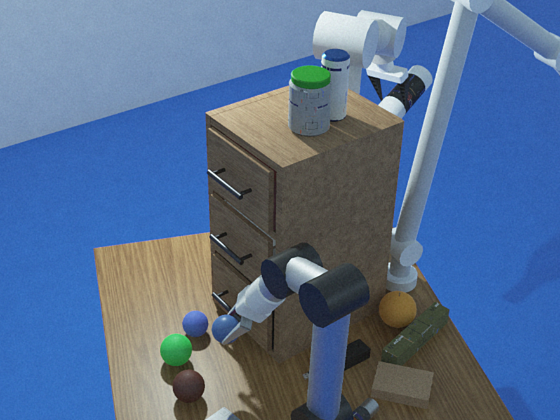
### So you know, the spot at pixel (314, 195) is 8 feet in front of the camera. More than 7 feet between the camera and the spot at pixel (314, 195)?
Yes

